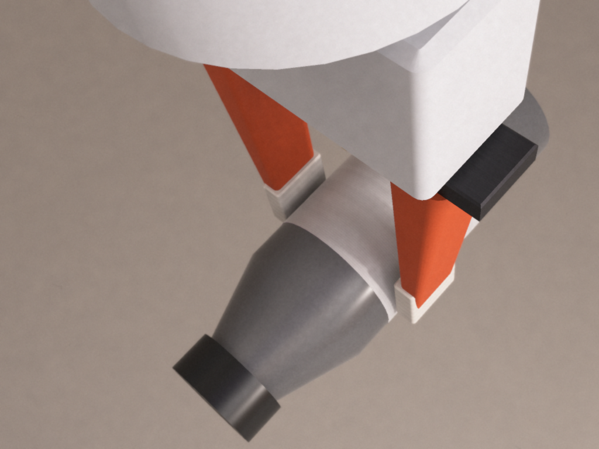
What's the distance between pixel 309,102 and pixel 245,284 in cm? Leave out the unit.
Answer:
9
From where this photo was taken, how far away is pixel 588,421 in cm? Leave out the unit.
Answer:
61.2
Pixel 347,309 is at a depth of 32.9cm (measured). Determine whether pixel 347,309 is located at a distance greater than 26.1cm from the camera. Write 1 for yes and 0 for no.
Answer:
1
